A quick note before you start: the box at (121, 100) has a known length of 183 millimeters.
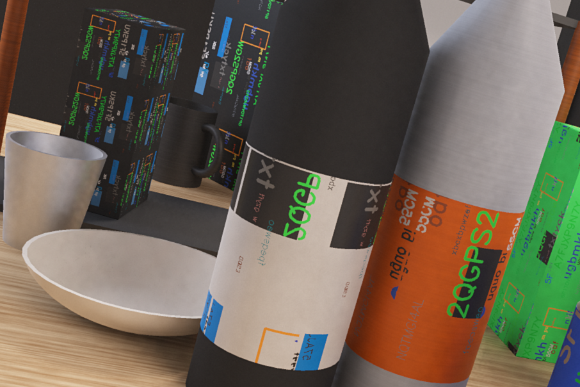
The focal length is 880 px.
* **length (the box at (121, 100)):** 183 millimeters.
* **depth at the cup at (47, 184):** 669 millimeters.
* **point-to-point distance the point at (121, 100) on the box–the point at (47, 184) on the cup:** 144 millimeters.
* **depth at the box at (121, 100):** 786 millimeters.
